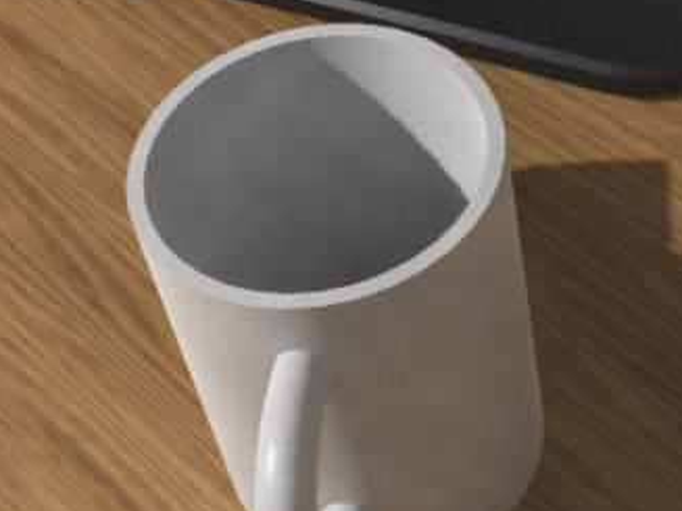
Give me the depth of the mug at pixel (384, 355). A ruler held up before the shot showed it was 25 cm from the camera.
25 cm
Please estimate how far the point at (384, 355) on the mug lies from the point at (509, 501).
5.6 cm
